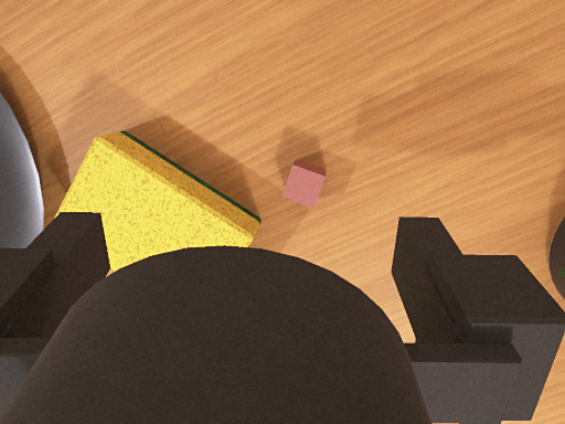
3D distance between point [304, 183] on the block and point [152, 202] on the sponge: 82 mm.
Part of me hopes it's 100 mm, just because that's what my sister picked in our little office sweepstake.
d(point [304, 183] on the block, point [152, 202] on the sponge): 82 mm.
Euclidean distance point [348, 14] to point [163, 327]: 220 mm.
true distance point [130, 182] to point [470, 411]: 195 mm.
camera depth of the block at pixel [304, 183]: 250 mm.
